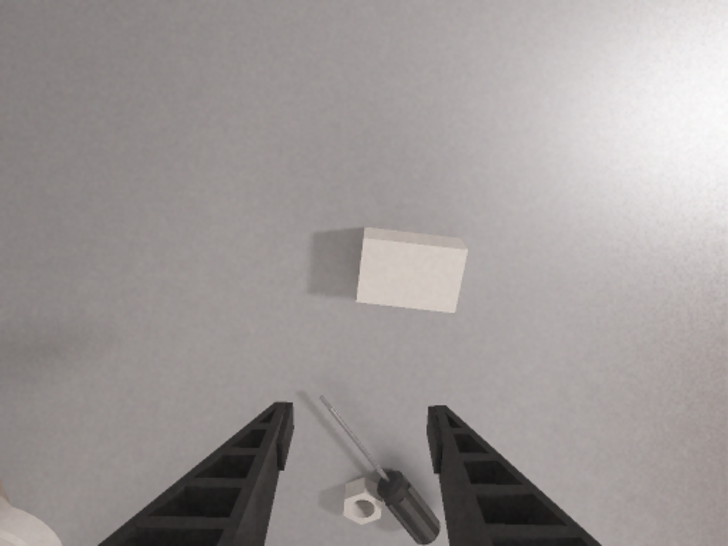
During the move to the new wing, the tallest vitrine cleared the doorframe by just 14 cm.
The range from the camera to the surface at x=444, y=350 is 27.3 cm.
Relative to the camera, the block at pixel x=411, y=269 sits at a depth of 23.1 cm.
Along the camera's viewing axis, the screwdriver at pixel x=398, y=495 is 28.8 cm out.
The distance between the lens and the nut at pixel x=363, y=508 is 31.3 cm.
